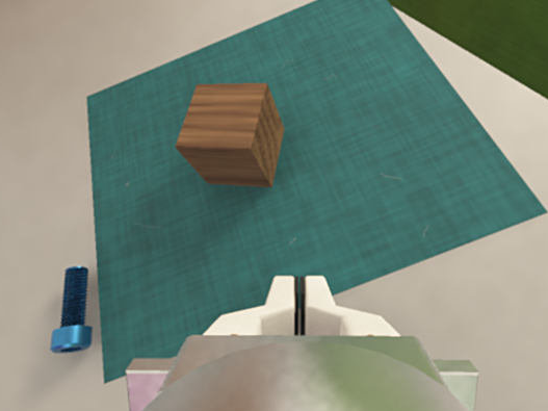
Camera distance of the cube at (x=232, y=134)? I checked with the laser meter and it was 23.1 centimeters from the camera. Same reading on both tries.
23.1 centimeters.
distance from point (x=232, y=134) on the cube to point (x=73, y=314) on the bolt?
15.9 centimeters.
